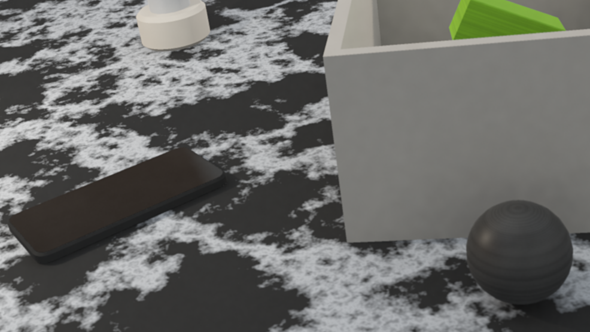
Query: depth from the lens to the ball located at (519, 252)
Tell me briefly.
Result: Around 43.7 centimetres.
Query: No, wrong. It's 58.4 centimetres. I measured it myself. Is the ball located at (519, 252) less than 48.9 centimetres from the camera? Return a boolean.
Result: false
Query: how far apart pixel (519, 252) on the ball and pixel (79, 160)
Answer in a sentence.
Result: It comes to 50.5 centimetres.
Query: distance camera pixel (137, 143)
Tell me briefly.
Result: Depth: 94.2 centimetres.
